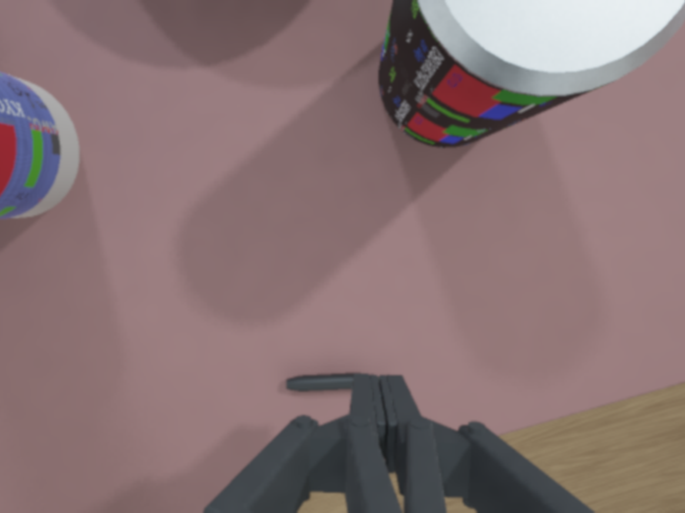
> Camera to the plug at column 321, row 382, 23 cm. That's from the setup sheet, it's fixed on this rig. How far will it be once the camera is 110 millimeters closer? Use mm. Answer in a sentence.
That comes to 120 millimeters.
